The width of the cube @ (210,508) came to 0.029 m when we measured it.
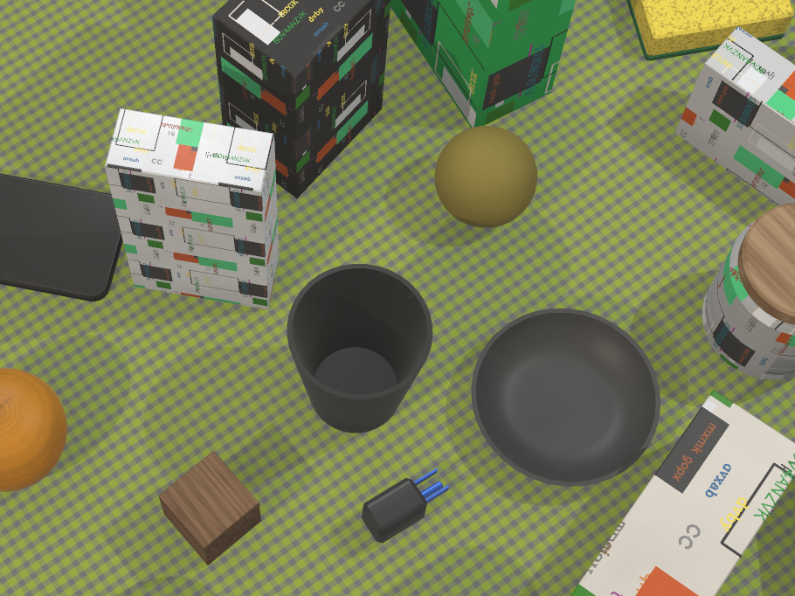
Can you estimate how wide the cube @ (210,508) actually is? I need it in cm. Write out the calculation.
Actual size: about 2.9 cm (your figure)
So the width is 2.9 cm.
